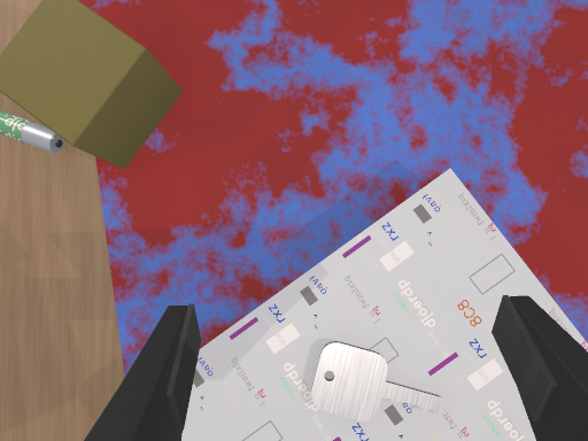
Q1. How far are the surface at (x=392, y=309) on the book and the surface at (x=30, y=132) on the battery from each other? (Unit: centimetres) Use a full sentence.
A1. Measured point to point, the surface at (x=392, y=309) on the book and the surface at (x=30, y=132) on the battery are 17.8 centimeters apart.

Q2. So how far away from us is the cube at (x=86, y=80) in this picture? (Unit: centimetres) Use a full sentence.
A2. The cube at (x=86, y=80) sits 17.3 centimeters from the camera.

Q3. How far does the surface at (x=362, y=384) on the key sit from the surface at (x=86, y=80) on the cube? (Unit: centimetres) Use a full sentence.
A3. Taking depth into account, the surface at (x=86, y=80) on the cube and the surface at (x=362, y=384) on the key are 15.6 centimeters apart.

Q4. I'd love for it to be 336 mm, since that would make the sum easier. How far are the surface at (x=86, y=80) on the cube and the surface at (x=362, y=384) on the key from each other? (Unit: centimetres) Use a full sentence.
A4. Going straight from the surface at (x=86, y=80) on the cube to the surface at (x=362, y=384) on the key covers 15.6 centimeters.

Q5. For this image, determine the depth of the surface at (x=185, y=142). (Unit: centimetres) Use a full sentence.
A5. The camera sees the surface at (x=185, y=142) at a depth of 21.5 centimeters.

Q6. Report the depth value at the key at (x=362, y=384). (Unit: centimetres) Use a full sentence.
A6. Seen from the camera, the key at (x=362, y=384) lies at a depth of 18.1 centimeters.

